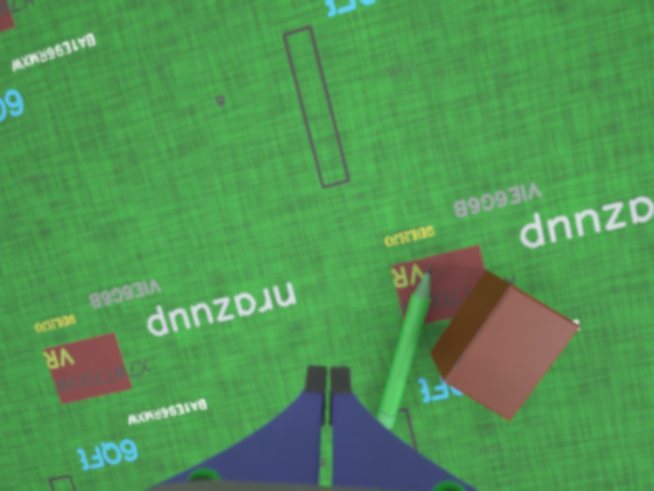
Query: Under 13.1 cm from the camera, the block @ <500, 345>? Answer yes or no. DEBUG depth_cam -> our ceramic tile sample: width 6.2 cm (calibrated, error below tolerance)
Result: No
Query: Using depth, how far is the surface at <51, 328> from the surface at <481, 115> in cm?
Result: roughly 27.8 cm
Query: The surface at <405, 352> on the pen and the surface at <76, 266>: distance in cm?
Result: About 19.8 cm.
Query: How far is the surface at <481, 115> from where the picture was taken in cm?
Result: That's 22.9 cm.
